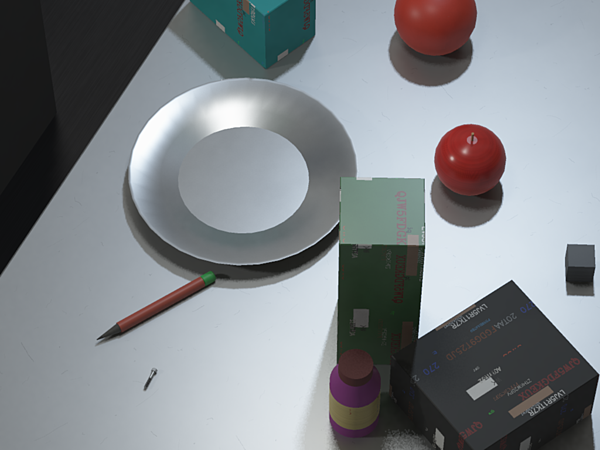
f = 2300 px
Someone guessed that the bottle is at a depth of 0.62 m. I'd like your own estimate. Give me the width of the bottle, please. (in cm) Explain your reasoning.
Distance from the camera ≈ 198.5 cm
Edge pixels: (329, 392), (380, 394)
Size in pixels = sqrt((380 - 329)^2 + (394 - 392)^2) = 51 px
Physical size = distance from the camera * size in pixels / focal length = 198.5 * 51 / 2300 = 4.4 cm
